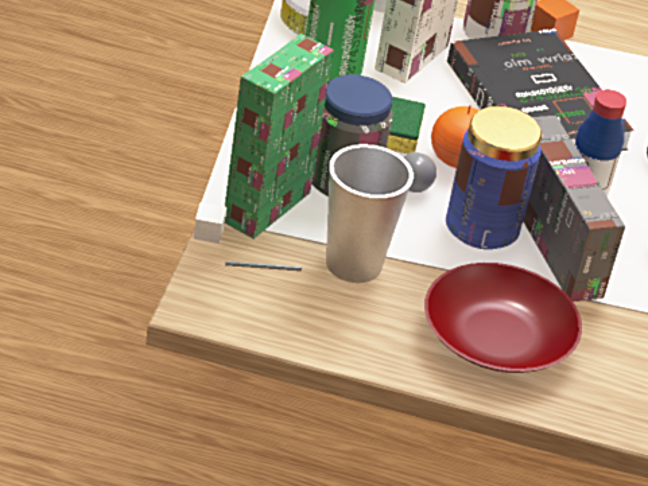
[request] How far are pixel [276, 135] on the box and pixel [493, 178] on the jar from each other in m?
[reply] 0.21m
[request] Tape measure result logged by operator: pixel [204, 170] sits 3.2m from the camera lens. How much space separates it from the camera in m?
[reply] 3.2m
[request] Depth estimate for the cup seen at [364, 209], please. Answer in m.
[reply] 1.85m
